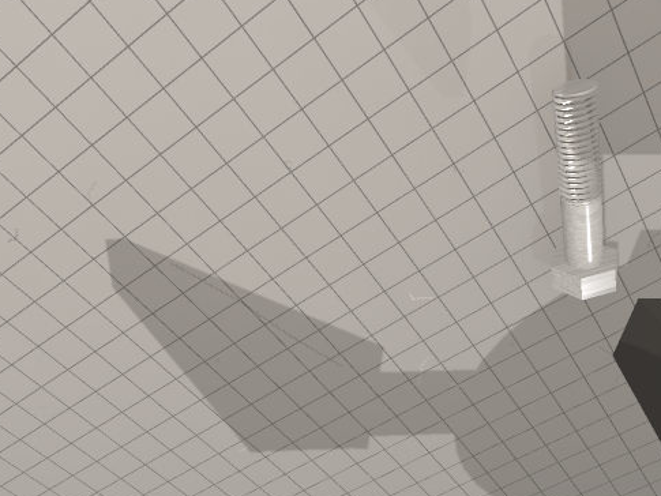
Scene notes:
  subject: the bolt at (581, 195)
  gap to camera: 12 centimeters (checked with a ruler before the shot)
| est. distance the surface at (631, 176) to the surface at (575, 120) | 3 centimeters |
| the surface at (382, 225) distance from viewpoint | 13 centimeters |
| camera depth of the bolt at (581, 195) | 12 centimeters |
